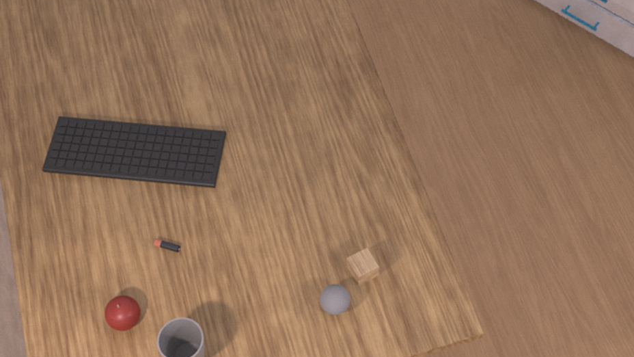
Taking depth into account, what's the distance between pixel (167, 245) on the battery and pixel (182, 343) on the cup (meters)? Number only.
0.2
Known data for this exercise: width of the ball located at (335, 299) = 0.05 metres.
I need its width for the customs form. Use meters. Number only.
0.05
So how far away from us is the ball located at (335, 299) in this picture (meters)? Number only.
1.55
